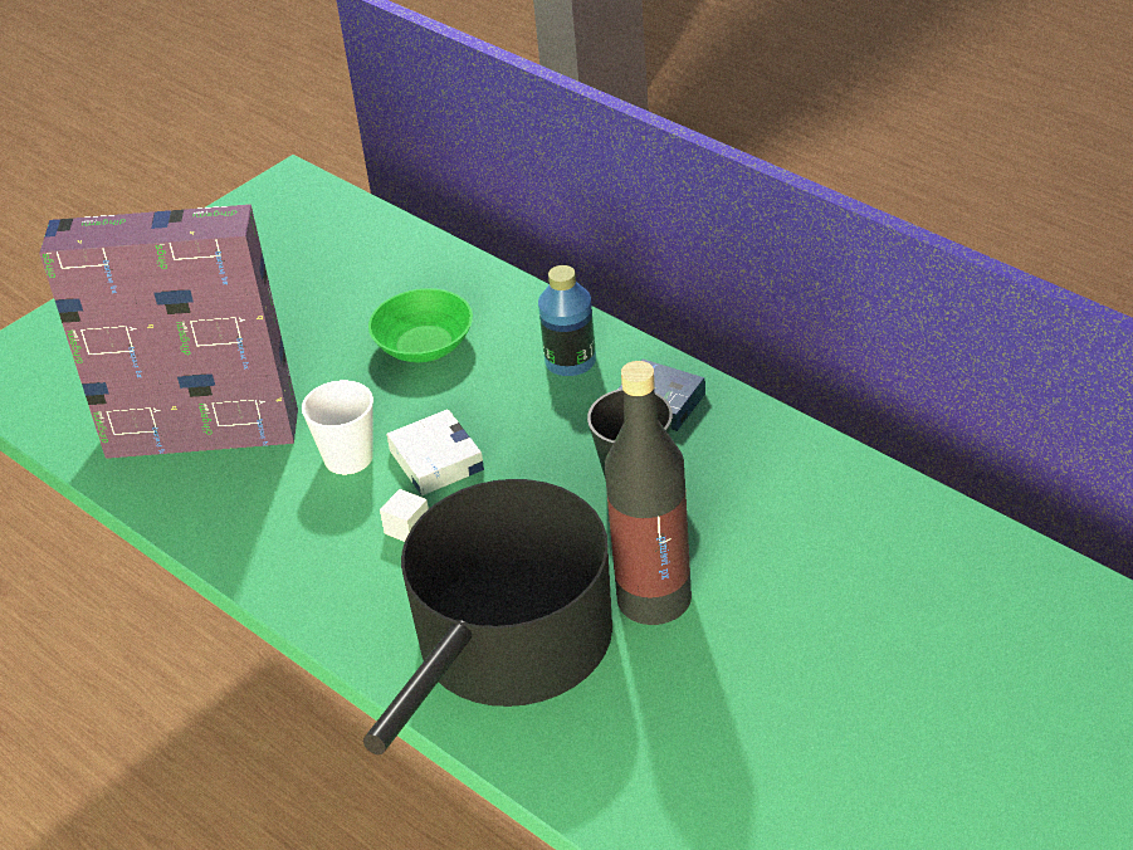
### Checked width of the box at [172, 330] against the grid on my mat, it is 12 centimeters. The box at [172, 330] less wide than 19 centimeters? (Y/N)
Y

